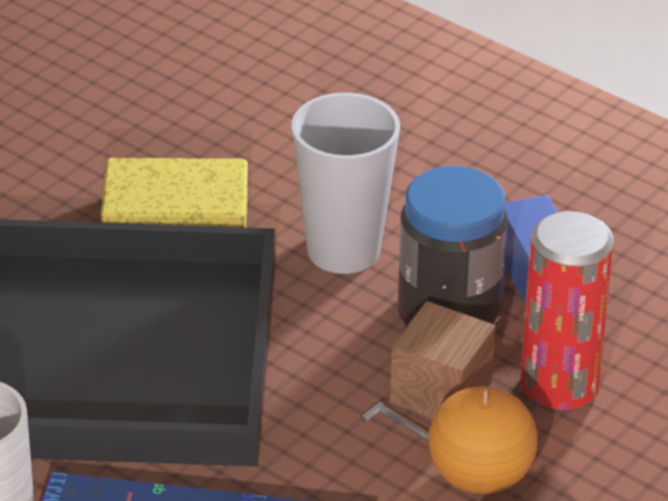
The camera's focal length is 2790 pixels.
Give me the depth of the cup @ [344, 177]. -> about 6.2 feet
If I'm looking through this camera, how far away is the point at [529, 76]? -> about 7 feet
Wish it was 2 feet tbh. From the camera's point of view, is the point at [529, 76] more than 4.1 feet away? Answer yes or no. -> yes
